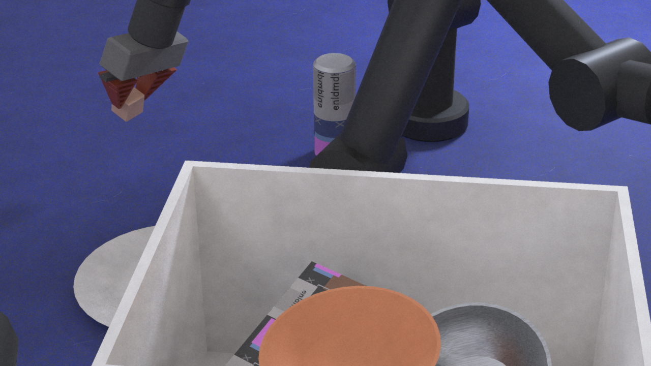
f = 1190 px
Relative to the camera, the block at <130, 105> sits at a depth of 56.4 in.
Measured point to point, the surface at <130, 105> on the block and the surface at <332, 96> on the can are 9.7 in apart.
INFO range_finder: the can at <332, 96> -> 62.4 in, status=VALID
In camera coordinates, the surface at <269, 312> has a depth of 44.3 in.
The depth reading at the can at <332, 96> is 62.4 in.
